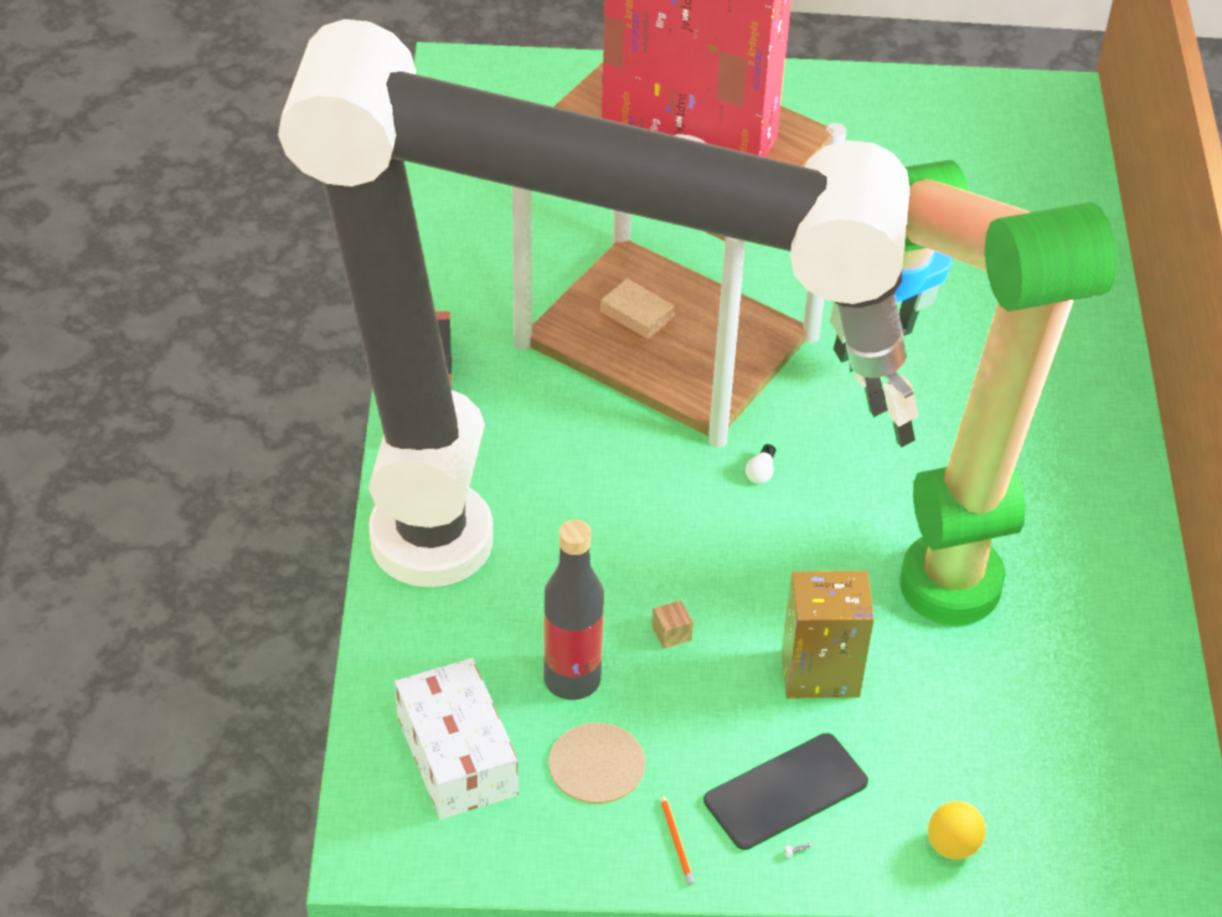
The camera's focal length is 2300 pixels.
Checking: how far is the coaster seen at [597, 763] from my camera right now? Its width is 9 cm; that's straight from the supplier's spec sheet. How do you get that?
Physical size = 9.0 cm (given)
Edges: (550, 763), (644, 763)
Size in pixels = 644 - 550 = 94 px
Depth = focal length · physical size / size in pixels = 2300 · 9.0 / 94 = 220.2 cm
